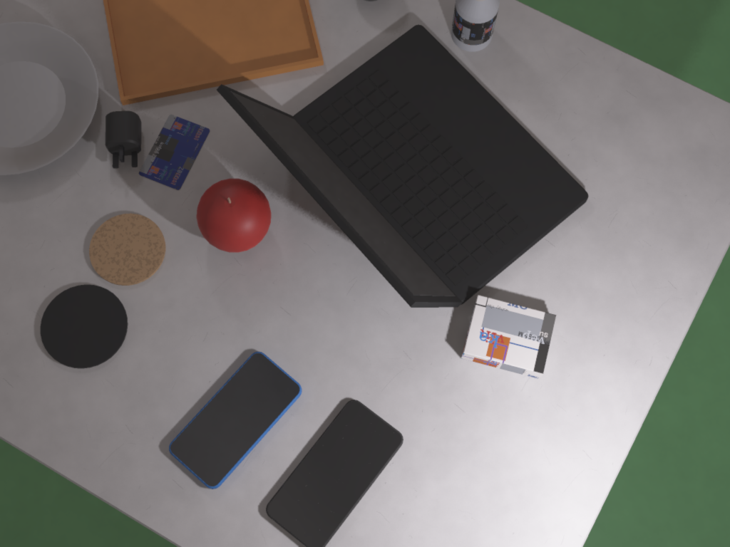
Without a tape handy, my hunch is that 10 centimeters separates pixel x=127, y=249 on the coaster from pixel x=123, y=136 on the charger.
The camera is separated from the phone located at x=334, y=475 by 108 centimeters.
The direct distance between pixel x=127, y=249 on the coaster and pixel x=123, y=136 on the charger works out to 13 centimeters.
